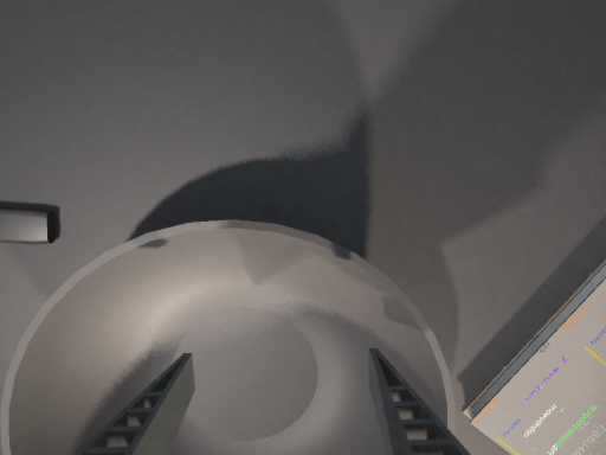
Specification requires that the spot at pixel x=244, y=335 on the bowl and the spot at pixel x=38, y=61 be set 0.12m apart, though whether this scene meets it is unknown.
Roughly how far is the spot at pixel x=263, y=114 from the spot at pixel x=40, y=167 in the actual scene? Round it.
Approx. 0.1m.
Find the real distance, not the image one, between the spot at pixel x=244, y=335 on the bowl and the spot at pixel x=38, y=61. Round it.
Approx. 0.16m.
